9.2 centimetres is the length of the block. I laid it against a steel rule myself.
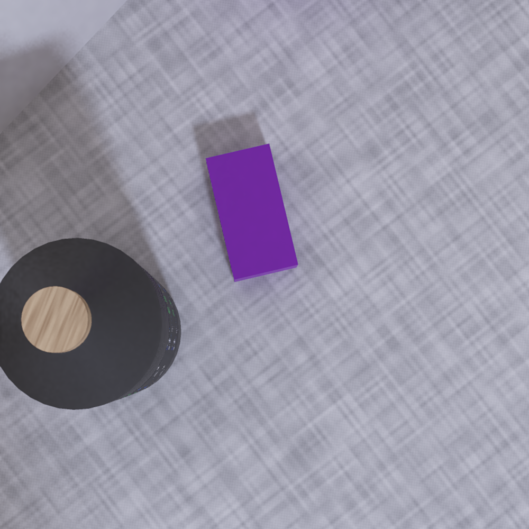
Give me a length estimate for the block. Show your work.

Physical size = 9.2 cm (as stated)
There's nothing to calculate: the length is 9.2 cm.
